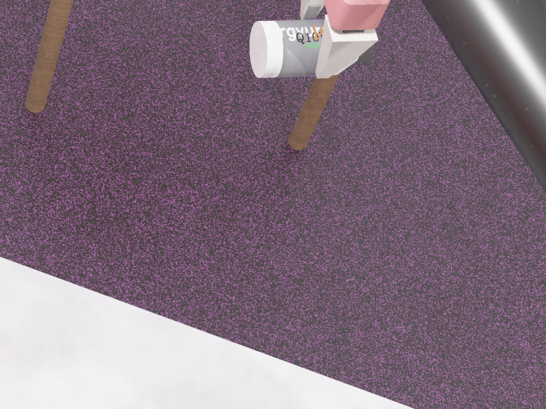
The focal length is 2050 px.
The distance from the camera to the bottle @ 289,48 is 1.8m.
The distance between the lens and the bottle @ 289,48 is 1.8m.
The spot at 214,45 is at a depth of 2.9m.
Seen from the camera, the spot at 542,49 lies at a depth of 1.5m.
